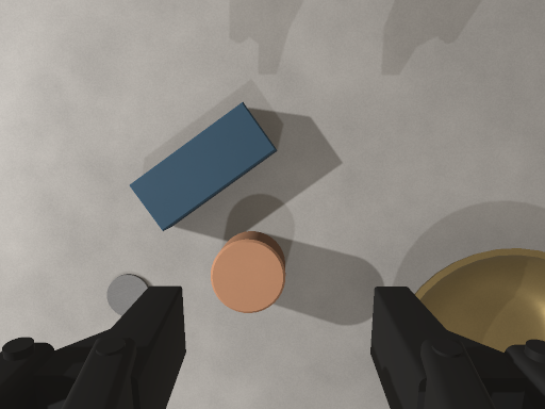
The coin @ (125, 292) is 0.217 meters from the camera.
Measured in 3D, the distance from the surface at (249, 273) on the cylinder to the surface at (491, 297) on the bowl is 0.121 meters.
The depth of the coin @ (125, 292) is 0.217 meters.
